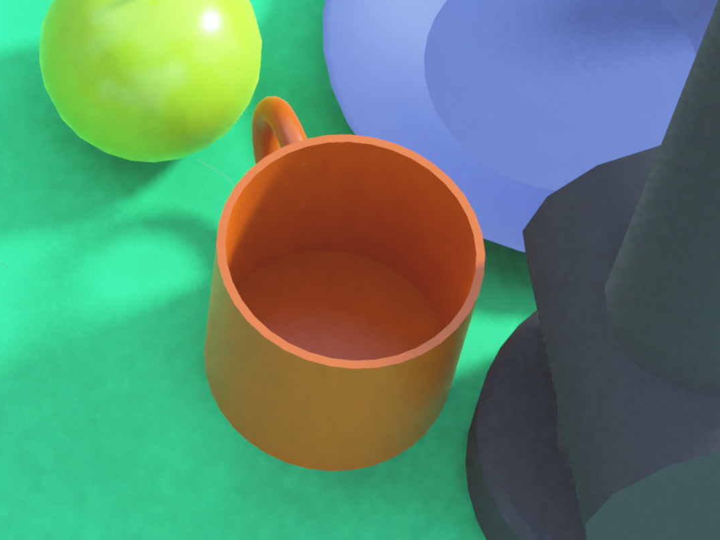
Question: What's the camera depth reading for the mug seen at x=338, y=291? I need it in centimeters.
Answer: 94.8 cm

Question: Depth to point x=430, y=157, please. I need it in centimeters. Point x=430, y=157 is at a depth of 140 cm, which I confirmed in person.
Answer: 140 cm

